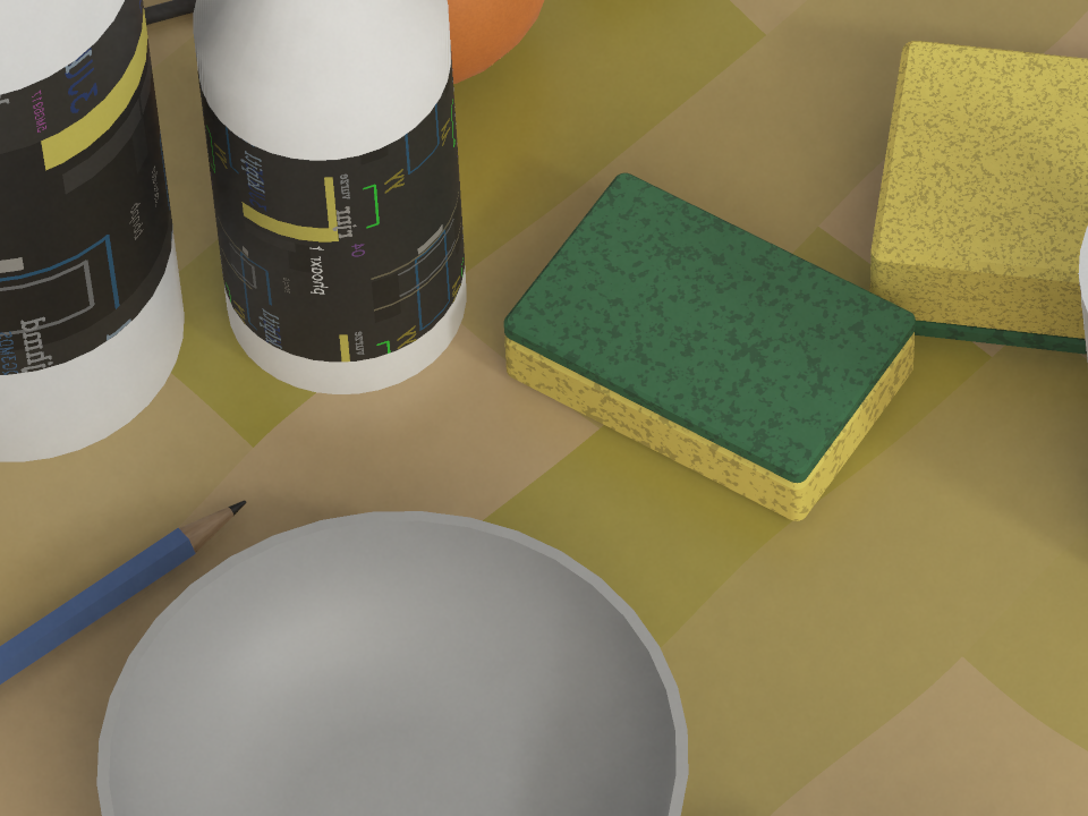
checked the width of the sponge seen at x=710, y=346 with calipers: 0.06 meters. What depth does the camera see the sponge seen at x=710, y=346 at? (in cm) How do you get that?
Physical size ~ 6.0 cm (given)
Edge pixels: (655, 449), (762, 239)
Size in the image = sqrt((762 - 655)**2 + (449 - 239)**2) = 236 px
Focal length ~ 5900 px
Distance from the camera = focal length * physical size / size in the image = 5900 * 6.0 / 236 = 150.0 cm
